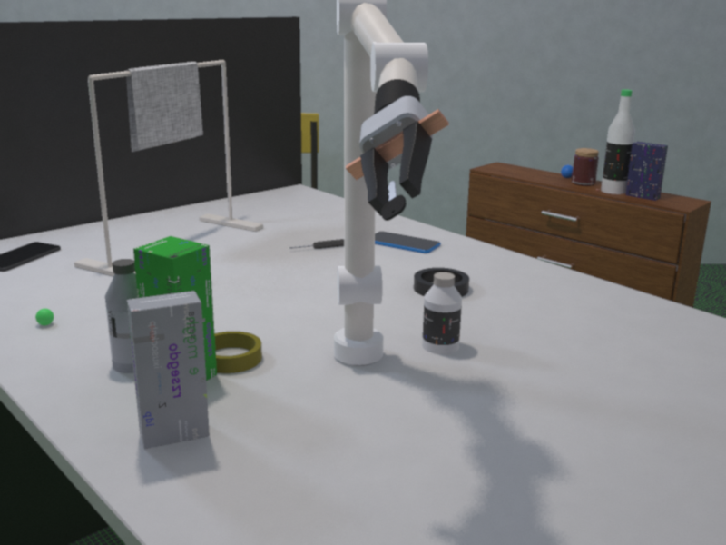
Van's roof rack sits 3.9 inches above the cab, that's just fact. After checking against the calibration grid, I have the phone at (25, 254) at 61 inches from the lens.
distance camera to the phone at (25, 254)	61 inches
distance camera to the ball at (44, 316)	48.8 inches
